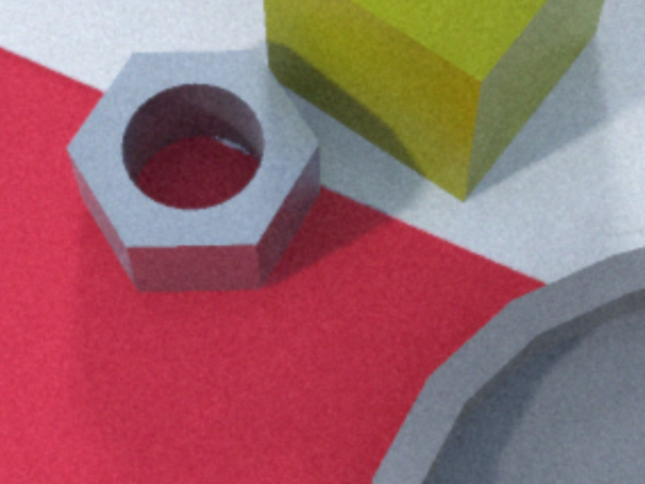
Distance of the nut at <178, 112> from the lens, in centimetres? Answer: 26.5 cm
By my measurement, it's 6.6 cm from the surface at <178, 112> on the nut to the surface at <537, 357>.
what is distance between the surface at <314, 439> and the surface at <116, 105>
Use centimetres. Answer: 5.7 cm
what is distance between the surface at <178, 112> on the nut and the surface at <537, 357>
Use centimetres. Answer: 6.6 cm
